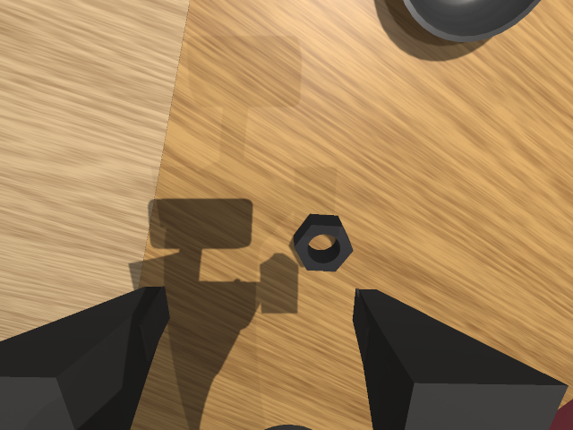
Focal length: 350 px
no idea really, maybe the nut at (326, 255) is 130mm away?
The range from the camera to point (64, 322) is 87mm.
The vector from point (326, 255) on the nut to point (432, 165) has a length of 104mm.
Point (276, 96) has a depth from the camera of 233mm.
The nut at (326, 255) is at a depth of 271mm.
